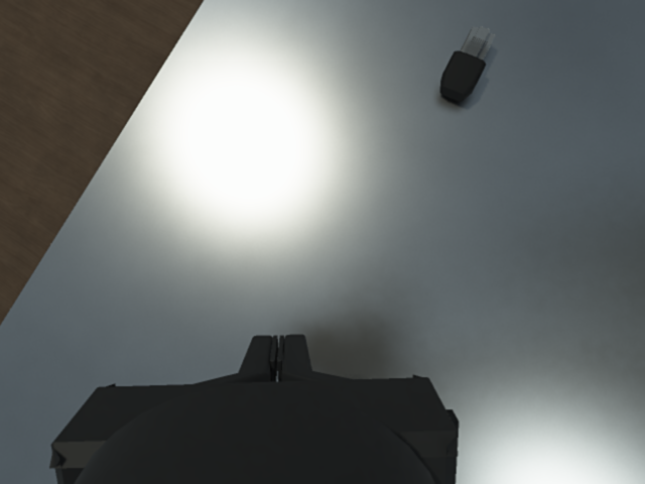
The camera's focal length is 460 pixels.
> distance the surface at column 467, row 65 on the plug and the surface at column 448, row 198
6.3 cm.
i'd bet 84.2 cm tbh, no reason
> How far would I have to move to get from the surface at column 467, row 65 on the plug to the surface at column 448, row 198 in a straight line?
6.3 cm.
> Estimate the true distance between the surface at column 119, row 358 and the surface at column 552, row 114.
24.5 cm.
